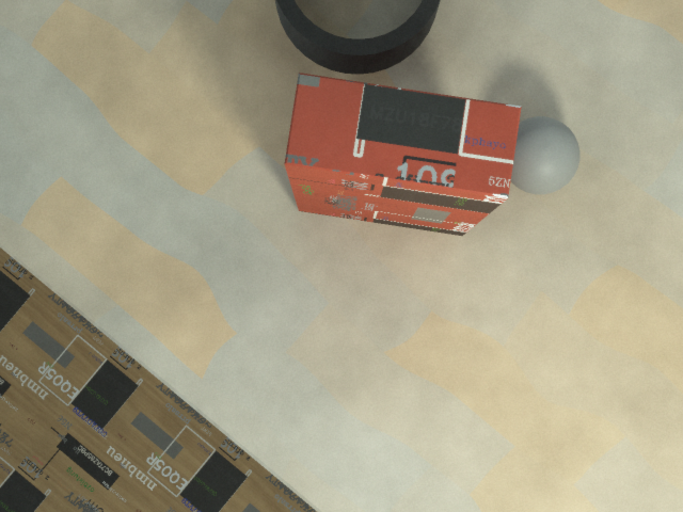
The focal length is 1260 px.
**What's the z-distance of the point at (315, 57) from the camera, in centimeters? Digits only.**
69.8

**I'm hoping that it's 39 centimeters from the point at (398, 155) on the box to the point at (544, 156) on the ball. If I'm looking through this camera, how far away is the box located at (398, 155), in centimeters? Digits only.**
51.7

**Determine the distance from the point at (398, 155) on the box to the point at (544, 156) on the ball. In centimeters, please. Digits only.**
17.3

